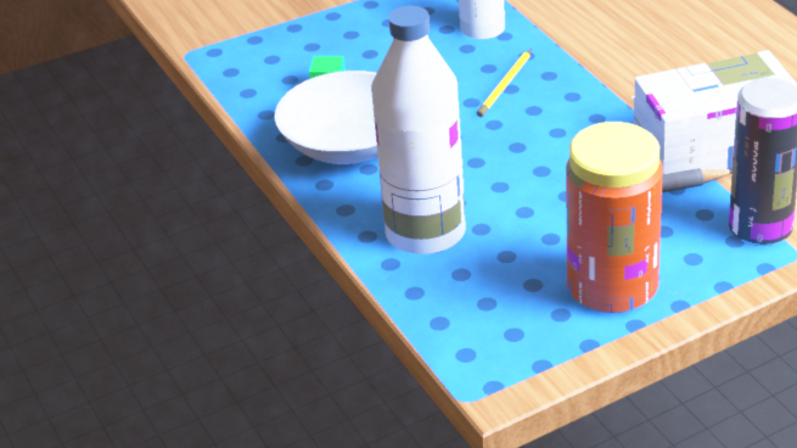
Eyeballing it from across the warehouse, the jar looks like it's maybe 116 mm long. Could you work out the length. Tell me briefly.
Maybe 147 mm.
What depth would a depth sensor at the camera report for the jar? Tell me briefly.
About 1168 mm from the camera.
